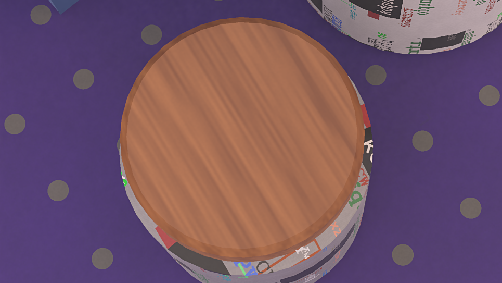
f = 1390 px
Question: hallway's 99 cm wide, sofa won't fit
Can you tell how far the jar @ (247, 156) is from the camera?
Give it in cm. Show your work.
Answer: True size ≈ 6.8 cm
Edges: (158, 242), (342, 67)
Apparent size = √((342 − 158)² + (242 − 67)²) = 254 px
Depth = focal length × true size / apparent size = 1390 × 6.8 / 254 = 37.2 cm
